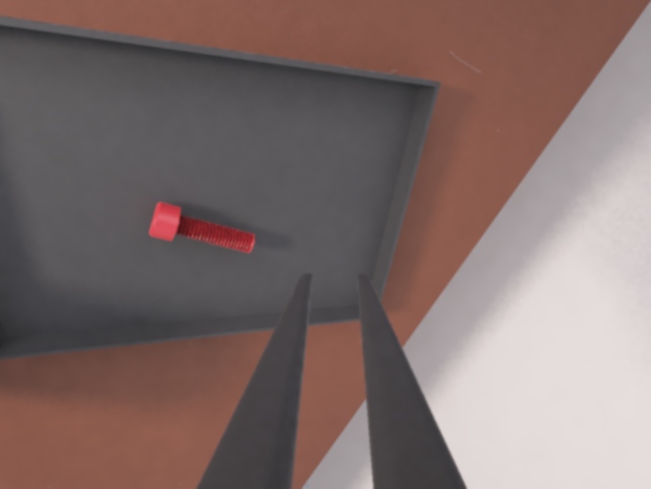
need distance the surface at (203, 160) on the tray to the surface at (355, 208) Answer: 9.7 centimetres
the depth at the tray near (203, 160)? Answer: 18.9 centimetres
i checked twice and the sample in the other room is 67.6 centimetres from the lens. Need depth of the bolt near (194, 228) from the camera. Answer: 19.2 centimetres
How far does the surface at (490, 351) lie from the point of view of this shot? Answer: 58 centimetres
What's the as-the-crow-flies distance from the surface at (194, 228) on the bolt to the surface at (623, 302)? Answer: 52.1 centimetres
